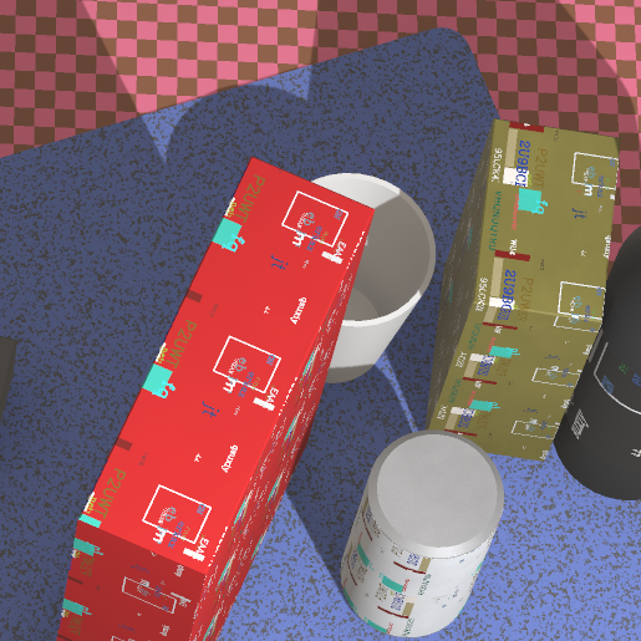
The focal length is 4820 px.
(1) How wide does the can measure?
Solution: 0.06 metres
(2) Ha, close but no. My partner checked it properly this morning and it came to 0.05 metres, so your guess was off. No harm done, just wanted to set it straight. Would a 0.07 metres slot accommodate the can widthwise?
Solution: yes
